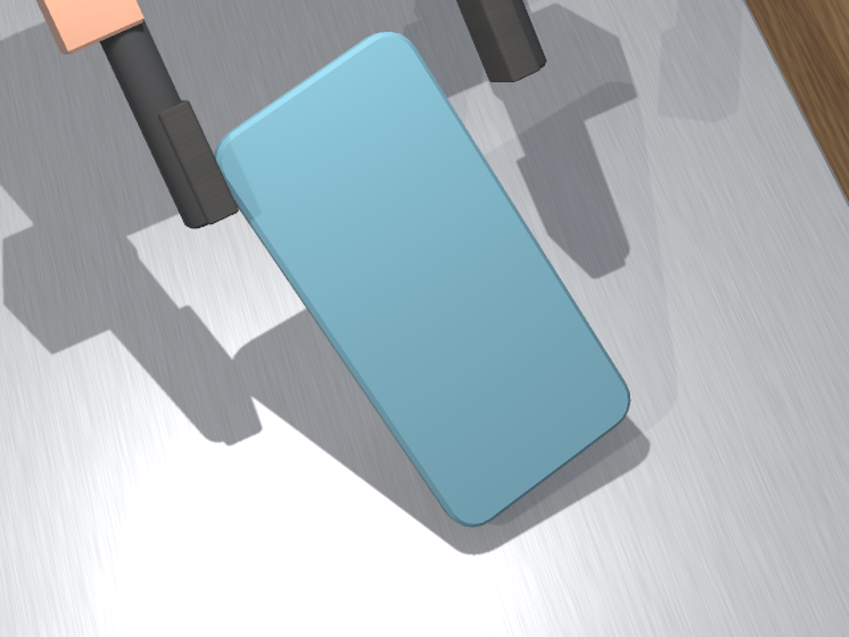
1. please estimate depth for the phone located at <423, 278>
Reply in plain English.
It's 0.539 m away.
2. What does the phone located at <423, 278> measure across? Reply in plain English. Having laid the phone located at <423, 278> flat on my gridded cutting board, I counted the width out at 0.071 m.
0.071 m
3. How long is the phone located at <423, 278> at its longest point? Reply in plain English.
0.147 m.
